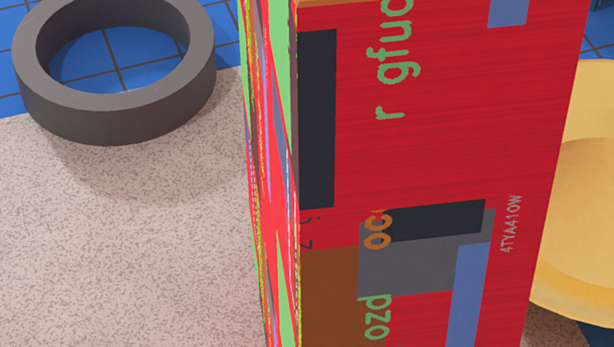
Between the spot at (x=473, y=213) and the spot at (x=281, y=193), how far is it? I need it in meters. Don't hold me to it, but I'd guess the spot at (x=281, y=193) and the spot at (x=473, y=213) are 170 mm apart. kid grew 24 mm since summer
approx. 0.063m
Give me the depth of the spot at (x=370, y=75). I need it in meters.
approx. 0.261m
